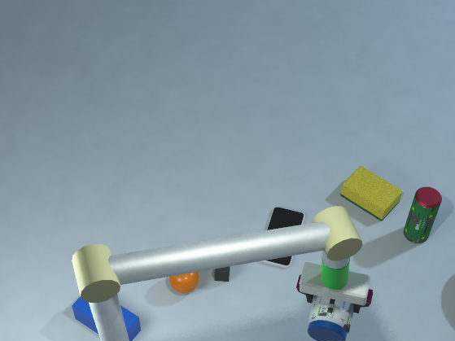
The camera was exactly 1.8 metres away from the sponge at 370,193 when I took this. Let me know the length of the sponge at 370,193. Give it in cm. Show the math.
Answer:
Distance from the camera = 180.0 cm (given)
Edges: (348, 178), (393, 207)
Size in the image = √((393 − 348)² + (207 − 178)²) = 54 px
Focal length ≈ 820 px
True size = distance from the camera × size in the image / focal length = 180.0 × 54 / 820 = 11.9 cm
